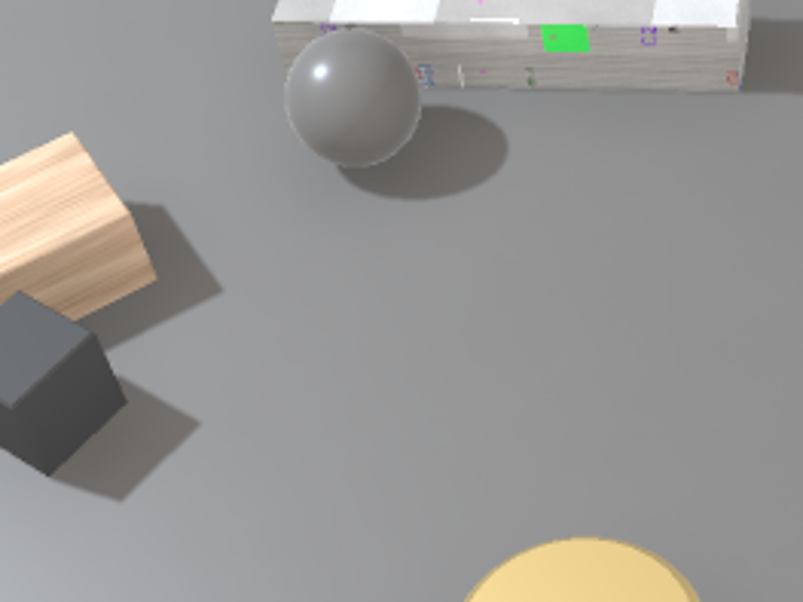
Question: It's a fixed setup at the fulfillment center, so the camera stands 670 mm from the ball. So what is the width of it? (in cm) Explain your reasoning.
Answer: Distance ≈ 67.0 cm (as stated)
Edge pixels: (305, 48), (402, 146)
Apparent span = √((402 − 305)² + (146 − 48)²) = 138 px
Focal length ≈ 1890 px
Physical span = distance × apparent span ÷ focal length = 67.0 × 138 ÷ 1890 = 4.9 cm
